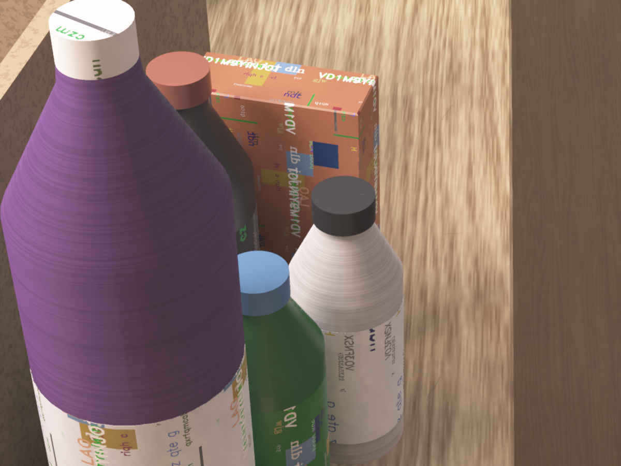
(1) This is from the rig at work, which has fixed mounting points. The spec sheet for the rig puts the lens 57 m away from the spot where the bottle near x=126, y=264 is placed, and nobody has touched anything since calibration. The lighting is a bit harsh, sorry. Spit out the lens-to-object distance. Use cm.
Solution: That 57 m doesn't fit this picture. I'd estimate 56.9 cm.
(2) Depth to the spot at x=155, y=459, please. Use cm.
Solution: about 62.9 cm
